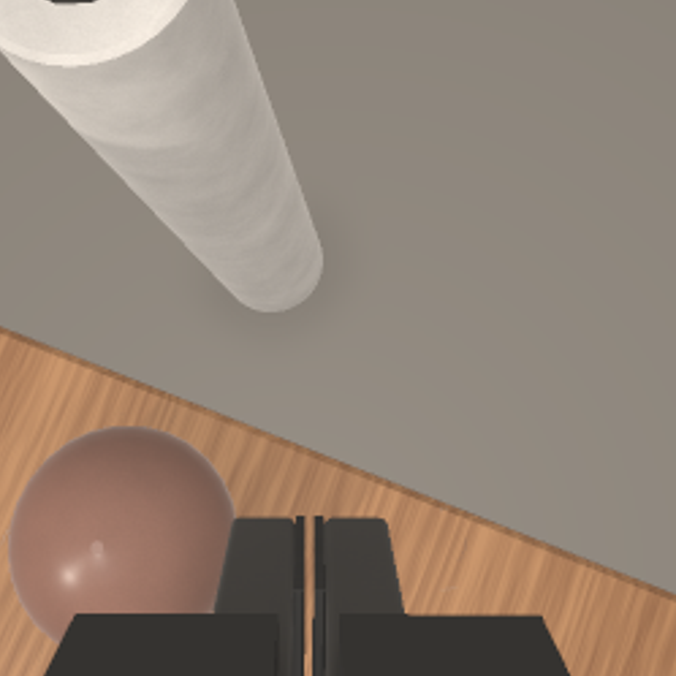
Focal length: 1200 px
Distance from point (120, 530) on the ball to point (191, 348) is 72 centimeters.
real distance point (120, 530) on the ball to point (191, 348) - 72 centimeters
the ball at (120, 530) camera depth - 33 centimeters
